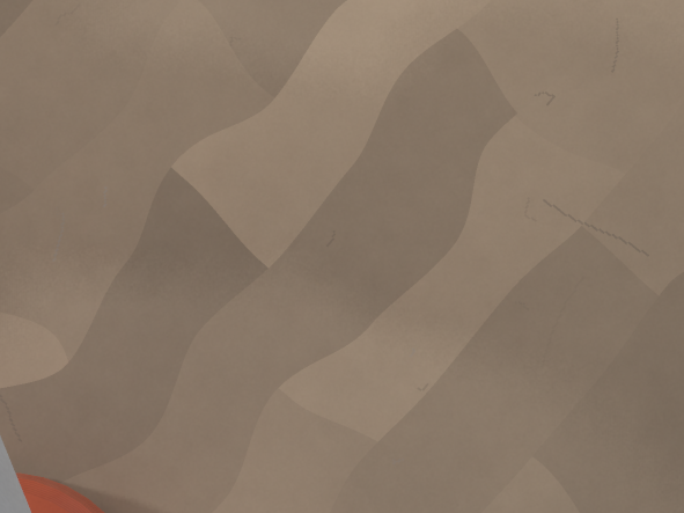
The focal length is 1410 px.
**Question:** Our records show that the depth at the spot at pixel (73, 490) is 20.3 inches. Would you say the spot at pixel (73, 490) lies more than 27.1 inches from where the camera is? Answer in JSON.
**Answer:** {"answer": false}

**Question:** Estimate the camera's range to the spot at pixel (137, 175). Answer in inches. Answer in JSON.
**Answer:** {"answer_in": 21.2}

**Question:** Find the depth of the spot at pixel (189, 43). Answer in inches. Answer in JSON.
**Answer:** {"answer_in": 21.5}

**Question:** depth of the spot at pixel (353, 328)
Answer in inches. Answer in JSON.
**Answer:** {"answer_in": 21.2}

